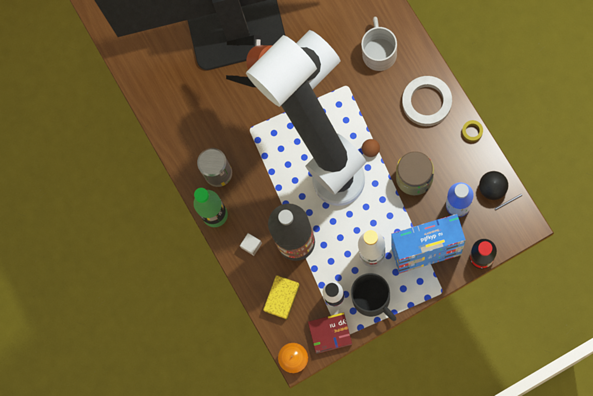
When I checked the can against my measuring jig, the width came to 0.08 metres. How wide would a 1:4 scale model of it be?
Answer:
0.02 metres
